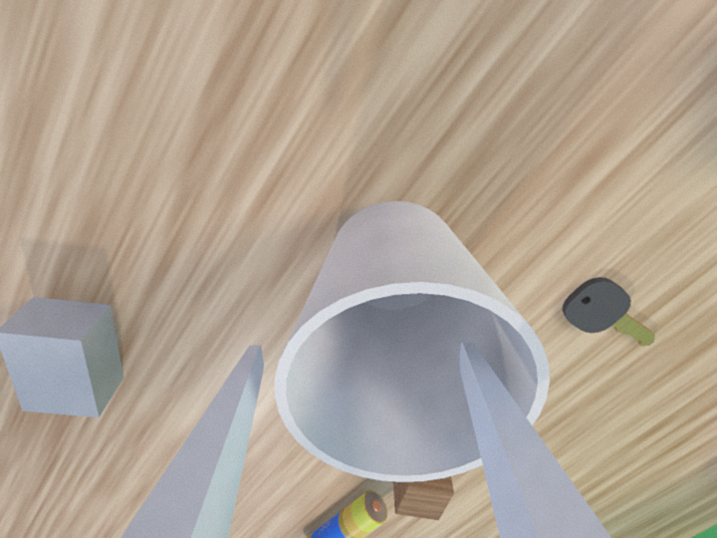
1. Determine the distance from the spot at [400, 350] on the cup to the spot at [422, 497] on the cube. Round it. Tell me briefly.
Roughly 10 centimeters in a straight line.
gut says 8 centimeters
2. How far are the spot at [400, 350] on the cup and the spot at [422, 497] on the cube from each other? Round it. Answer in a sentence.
I'd say 10 centimeters.
